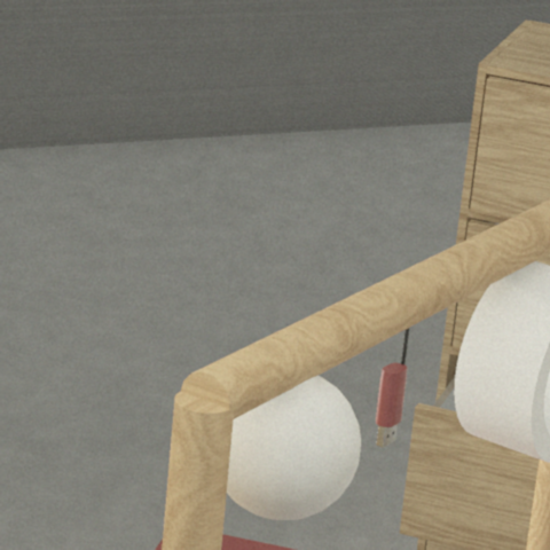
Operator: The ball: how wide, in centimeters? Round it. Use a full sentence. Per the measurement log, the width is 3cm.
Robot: The ball measures 3cm across.
